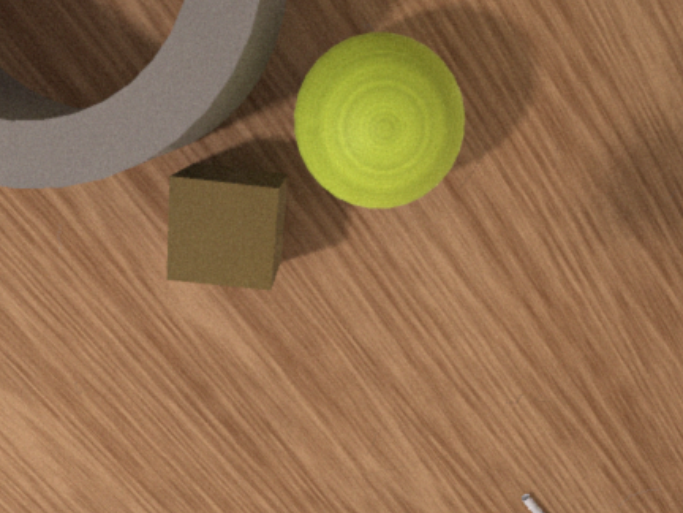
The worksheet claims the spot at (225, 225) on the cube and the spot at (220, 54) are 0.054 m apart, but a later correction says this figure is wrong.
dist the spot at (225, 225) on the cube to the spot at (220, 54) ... 0.046 m
